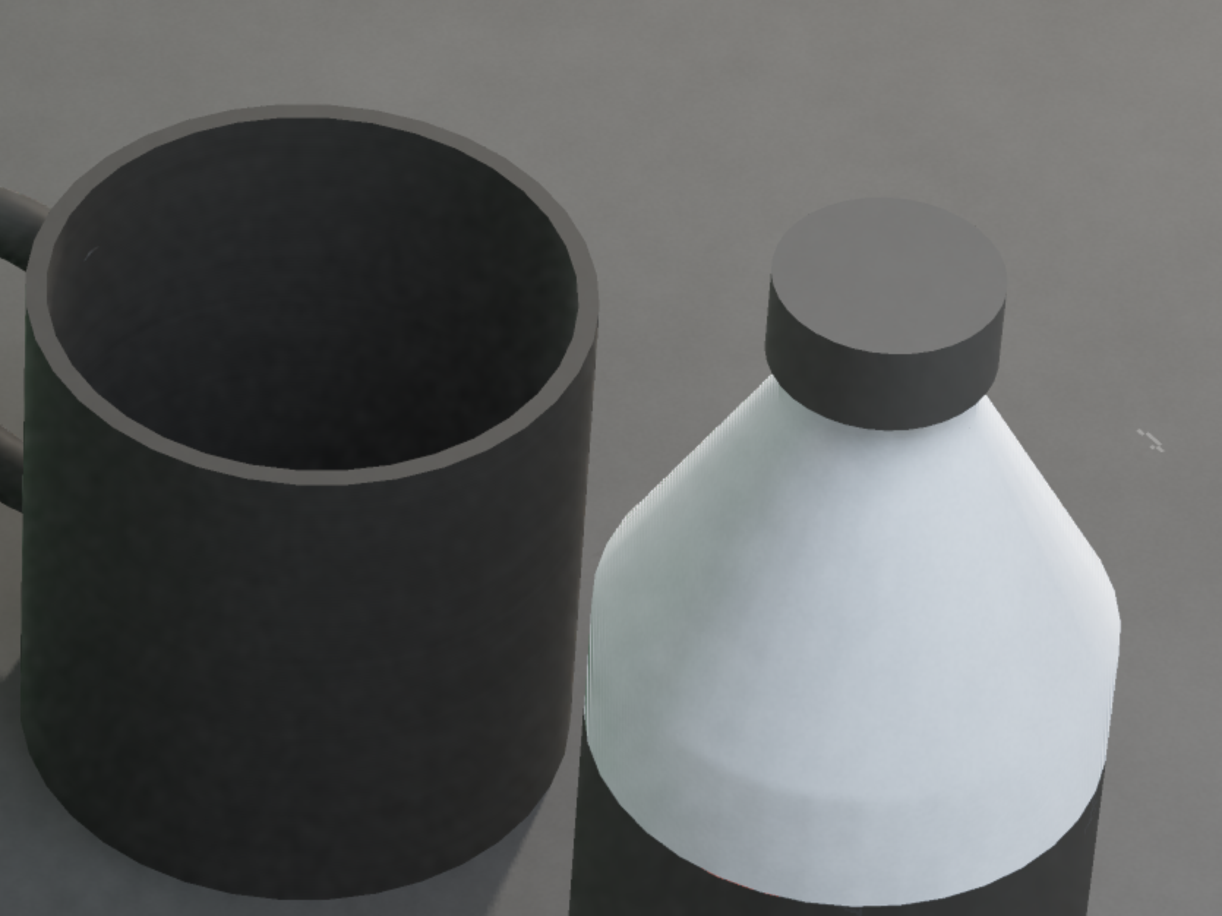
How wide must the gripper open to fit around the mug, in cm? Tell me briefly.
Close to 8.7 centimetres.
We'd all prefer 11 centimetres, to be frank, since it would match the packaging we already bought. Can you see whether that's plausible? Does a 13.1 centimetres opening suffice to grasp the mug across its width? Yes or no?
yes
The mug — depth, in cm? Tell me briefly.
I'd estimate 132.7 centimetres.
